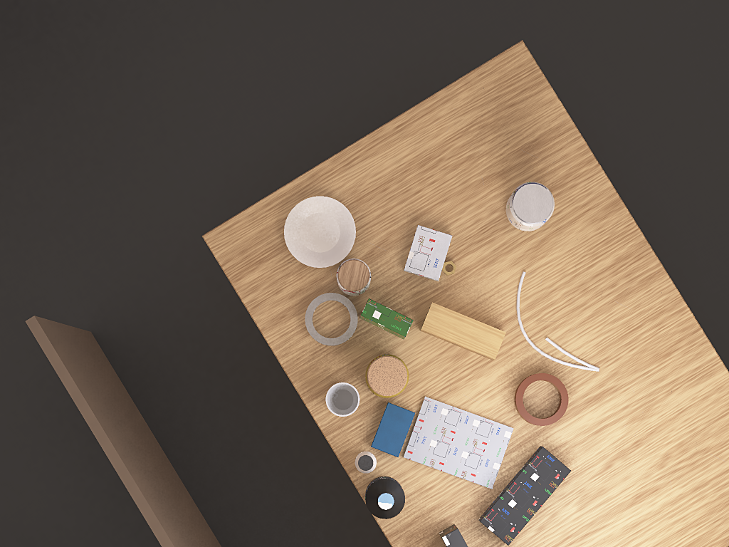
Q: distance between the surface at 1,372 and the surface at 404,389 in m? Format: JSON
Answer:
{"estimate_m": 1.17}
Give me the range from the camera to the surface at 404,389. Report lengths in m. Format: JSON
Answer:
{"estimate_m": 4.59}
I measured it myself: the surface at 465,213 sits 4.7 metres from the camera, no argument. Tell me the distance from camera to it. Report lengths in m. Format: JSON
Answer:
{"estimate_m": 4.7}
